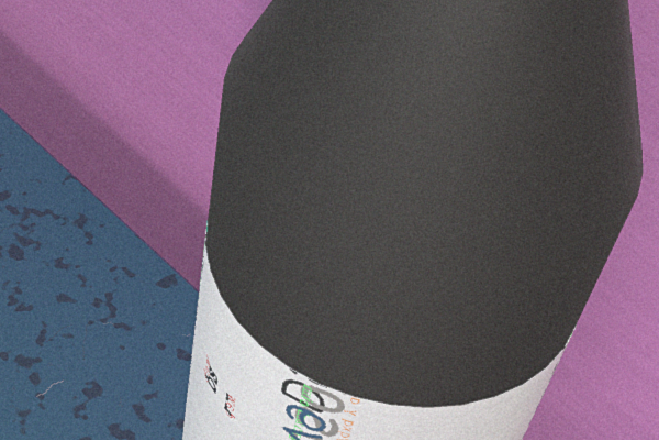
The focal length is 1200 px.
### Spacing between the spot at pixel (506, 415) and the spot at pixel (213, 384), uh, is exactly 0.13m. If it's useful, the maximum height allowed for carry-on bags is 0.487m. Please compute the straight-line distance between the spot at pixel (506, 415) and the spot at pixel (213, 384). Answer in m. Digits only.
0.13

